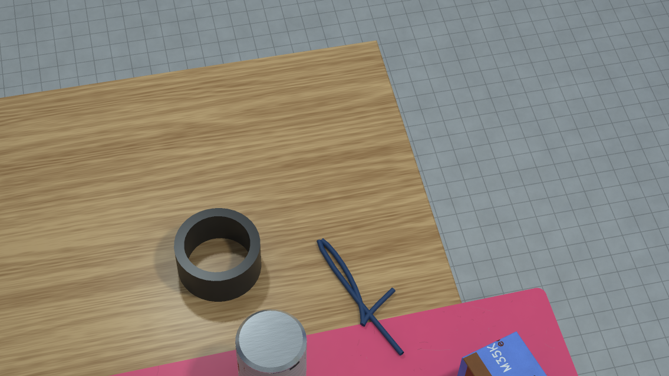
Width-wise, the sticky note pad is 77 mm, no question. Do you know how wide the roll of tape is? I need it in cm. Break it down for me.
Depth ≈ 132.9 cm
Edges: (175, 254), (260, 254)
Size in pixels = 260 - 175 = 85 px
Focal length ≈ 1160 px
True size = depth × size in pixels / focal length = 132.9 × 85 / 1160 = 9.7 cm
